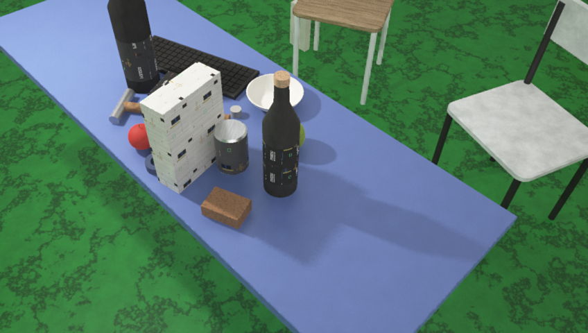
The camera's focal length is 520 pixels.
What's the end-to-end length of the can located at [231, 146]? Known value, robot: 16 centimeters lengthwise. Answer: 16 centimeters
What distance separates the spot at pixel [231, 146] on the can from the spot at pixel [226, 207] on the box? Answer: 17.2 centimeters
